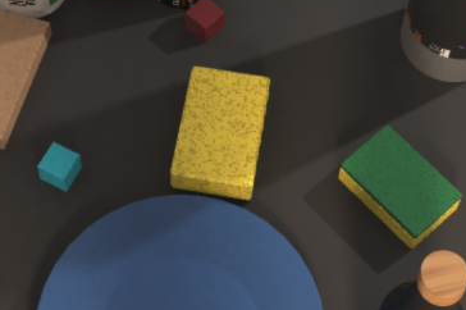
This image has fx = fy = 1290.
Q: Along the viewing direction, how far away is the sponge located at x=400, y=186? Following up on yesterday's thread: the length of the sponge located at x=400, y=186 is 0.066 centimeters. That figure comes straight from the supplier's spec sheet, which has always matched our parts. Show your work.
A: 0.066 centimeters can't be right, so I'll go by the picture.
Actual size ≈ 8.8 cm
Edge pixels: (360, 148), (438, 223)
Size in the image = √((438 − 360)² + (223 − 148)²) = 108 px
Depth = focal length × actual size / size in the image = 1290 × 8.8 / 108 = 105.1 cm
